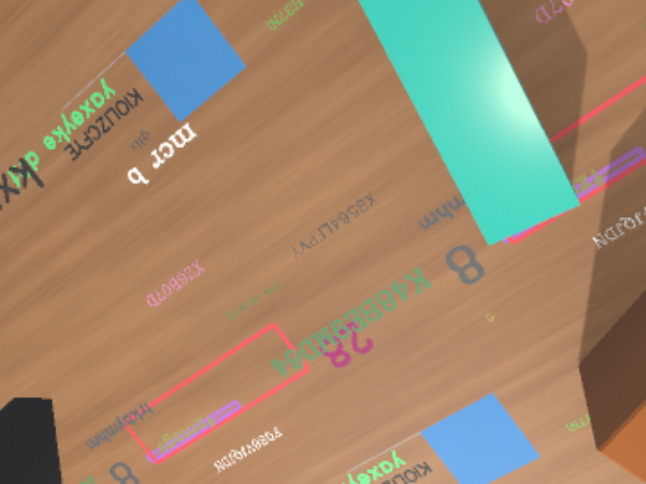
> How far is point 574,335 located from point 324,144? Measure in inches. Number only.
4
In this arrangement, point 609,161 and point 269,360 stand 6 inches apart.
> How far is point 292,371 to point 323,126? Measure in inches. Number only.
4
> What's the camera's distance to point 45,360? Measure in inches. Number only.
12
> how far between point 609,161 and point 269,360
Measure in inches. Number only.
6
